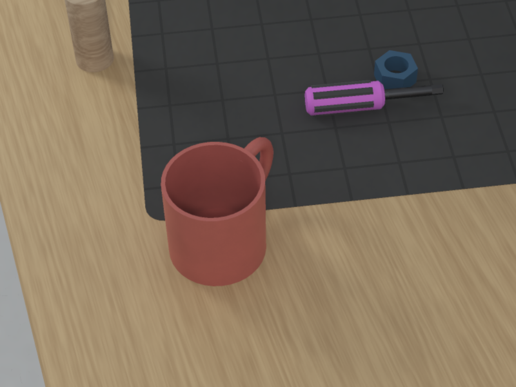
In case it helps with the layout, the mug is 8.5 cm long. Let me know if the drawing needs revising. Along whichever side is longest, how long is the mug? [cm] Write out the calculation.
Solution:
Physical size ≈ 8.5 cm (your figure)
There's nothing to calculate: the length is 8.5 cm.
